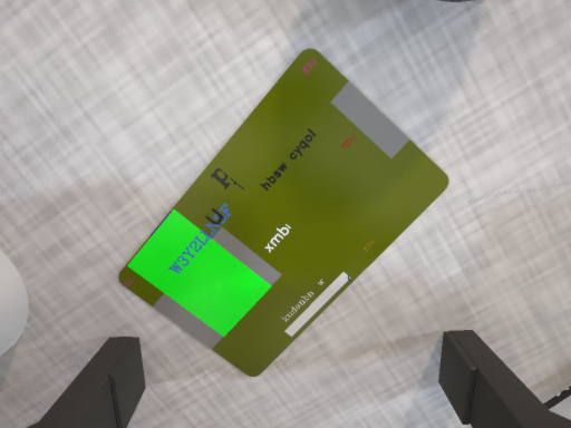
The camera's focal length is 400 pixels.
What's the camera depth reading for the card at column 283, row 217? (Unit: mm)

112 mm

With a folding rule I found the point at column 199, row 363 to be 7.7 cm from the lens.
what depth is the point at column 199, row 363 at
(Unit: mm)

77 mm

